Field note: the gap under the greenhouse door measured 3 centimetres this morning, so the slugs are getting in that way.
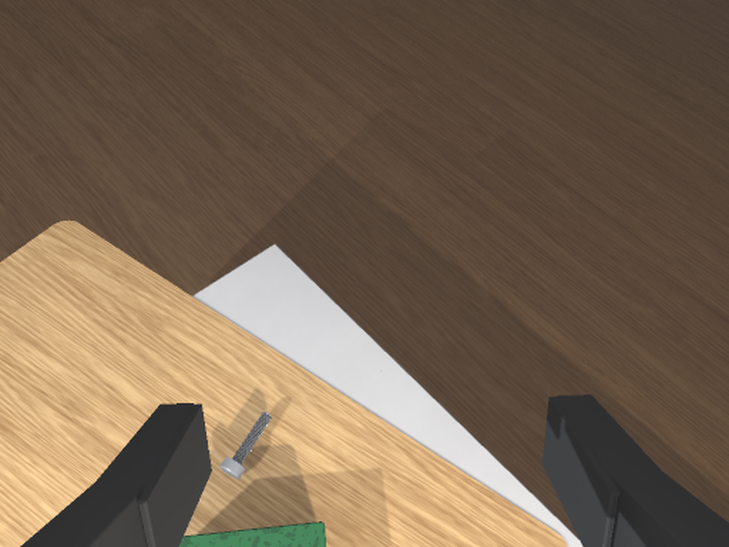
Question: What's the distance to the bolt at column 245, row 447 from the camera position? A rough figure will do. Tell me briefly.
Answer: Close to 40 centimetres.

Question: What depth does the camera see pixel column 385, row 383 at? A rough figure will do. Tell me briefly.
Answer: I'd say 47 centimetres.

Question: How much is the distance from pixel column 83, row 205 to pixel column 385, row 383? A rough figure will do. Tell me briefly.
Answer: Roughly 110 centimetres.

